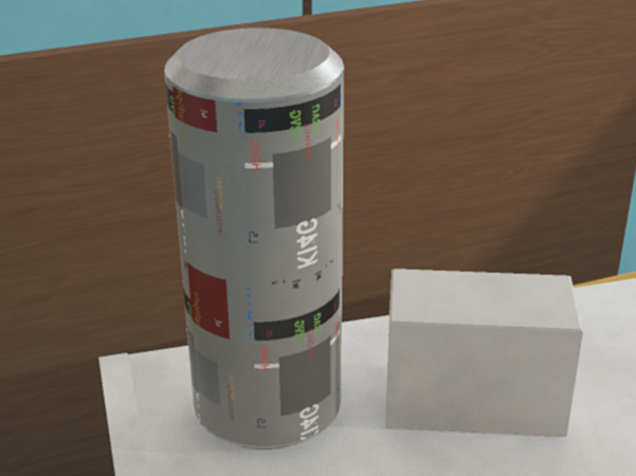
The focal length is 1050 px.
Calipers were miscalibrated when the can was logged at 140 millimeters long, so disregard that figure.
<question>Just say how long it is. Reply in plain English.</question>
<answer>The true length of the can, not its pixel size, is 138 millimeters.</answer>
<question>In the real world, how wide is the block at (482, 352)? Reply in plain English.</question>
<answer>Measured across, the block at (482, 352) comes to 63 millimeters.</answer>
